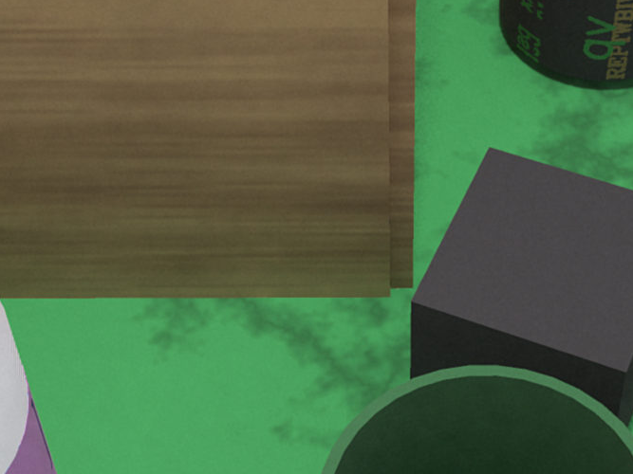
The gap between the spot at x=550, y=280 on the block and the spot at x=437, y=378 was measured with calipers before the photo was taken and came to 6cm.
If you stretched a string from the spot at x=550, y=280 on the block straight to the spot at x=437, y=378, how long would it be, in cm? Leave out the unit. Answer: 6
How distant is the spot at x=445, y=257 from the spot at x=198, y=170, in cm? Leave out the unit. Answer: 8
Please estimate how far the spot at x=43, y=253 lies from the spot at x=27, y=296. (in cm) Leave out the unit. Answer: 2.4
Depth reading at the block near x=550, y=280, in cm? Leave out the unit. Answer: 45.8
